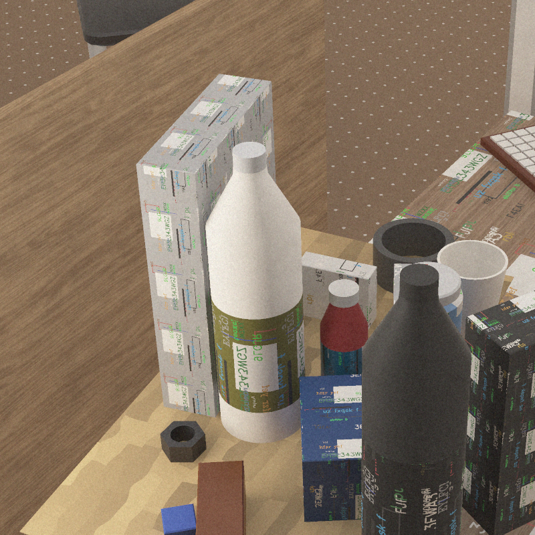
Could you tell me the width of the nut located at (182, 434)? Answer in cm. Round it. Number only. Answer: 4
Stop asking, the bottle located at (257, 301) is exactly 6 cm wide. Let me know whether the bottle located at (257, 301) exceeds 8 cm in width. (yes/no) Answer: No
